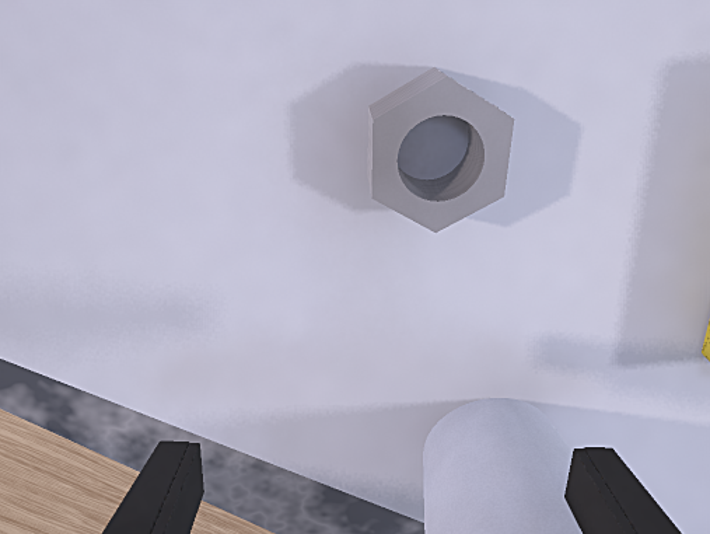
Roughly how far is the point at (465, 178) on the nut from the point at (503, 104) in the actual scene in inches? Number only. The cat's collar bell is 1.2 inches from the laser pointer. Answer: 1
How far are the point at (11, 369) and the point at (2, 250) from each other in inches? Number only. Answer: 2
